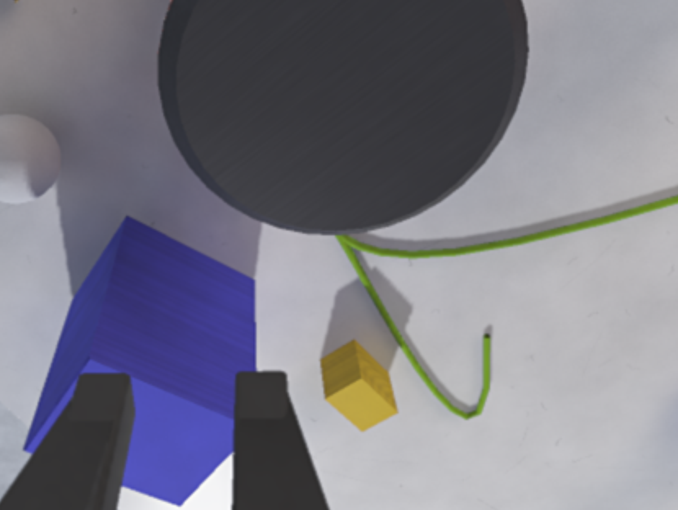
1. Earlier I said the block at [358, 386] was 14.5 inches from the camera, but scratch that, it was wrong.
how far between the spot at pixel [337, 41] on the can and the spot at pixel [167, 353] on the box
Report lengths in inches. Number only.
5.4
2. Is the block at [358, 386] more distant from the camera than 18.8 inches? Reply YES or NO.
NO
